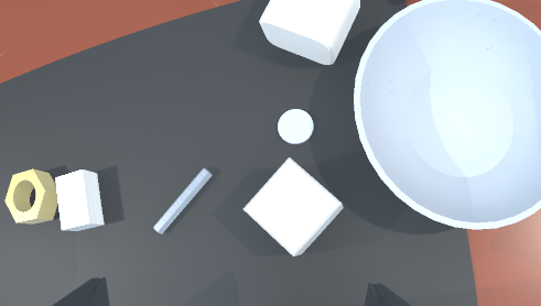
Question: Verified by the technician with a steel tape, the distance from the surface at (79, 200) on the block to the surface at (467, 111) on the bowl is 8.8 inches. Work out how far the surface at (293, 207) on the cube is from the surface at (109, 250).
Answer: ~4.8 inches

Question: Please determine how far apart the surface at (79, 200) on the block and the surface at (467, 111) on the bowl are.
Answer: 8.8 inches

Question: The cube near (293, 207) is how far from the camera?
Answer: ~7.7 inches

